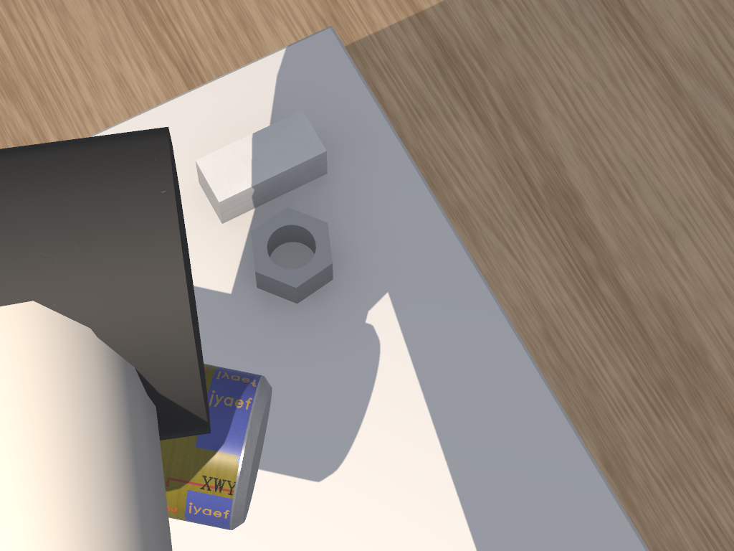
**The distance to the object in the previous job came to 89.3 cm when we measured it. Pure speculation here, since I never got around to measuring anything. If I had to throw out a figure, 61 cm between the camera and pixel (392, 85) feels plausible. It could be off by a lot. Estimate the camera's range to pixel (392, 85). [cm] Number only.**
195

